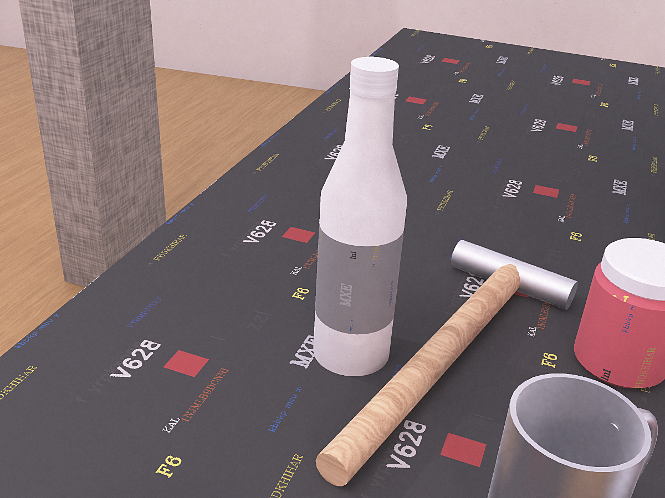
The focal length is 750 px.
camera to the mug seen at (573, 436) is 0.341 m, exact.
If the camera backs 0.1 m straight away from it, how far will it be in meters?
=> 0.441
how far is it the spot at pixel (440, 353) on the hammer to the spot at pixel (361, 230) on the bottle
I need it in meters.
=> 0.099
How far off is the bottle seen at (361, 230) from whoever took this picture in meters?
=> 0.402
